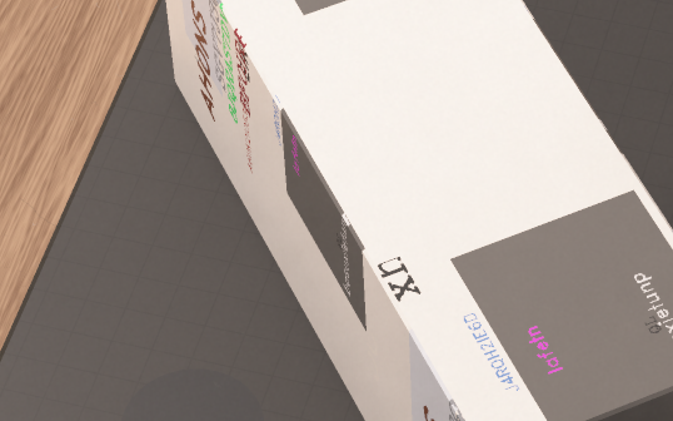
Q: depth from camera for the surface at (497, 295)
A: 31.6 inches.
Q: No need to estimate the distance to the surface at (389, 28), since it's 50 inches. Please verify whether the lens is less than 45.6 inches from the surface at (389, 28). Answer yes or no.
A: No.
